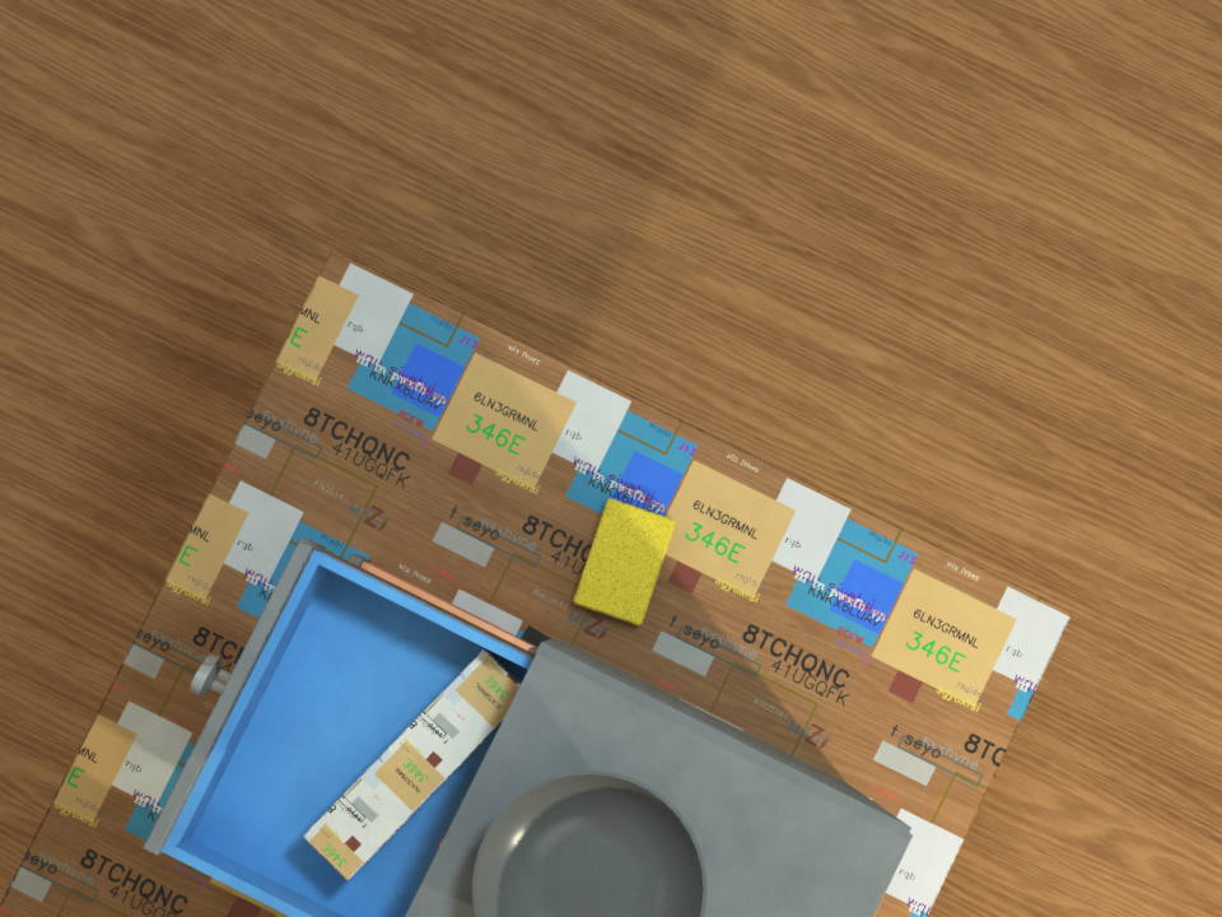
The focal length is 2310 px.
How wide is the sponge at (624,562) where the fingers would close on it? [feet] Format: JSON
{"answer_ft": 0.2}

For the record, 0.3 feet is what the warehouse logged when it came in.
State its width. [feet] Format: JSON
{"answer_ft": 0.3}

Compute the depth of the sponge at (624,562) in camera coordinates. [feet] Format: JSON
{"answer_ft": 9.7}

